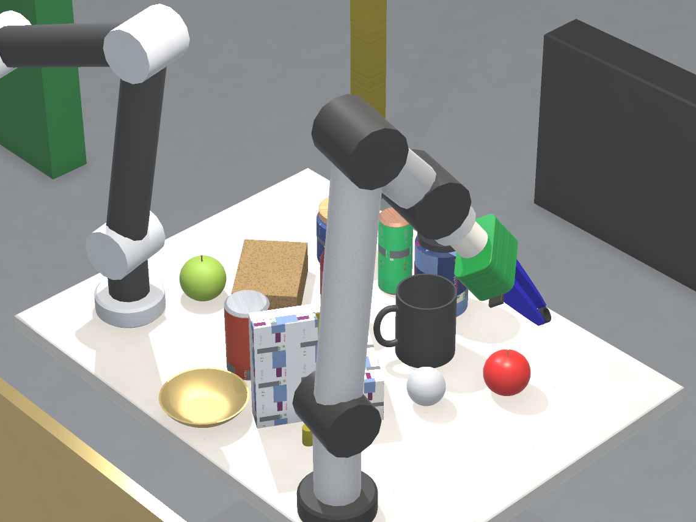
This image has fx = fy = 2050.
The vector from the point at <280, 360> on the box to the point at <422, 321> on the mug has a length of 0.24 m.
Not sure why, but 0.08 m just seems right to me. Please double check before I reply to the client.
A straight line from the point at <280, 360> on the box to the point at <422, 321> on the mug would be 0.24 m long.
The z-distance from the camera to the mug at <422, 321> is 2.99 m.
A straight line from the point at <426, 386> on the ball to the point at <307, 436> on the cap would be 0.19 m long.
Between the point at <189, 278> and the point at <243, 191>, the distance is 1.42 m.
